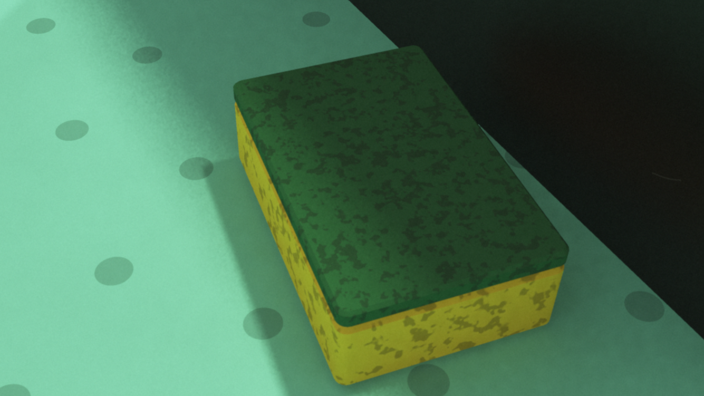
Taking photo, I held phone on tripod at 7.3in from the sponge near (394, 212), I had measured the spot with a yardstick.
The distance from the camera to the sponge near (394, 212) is 7.3in.
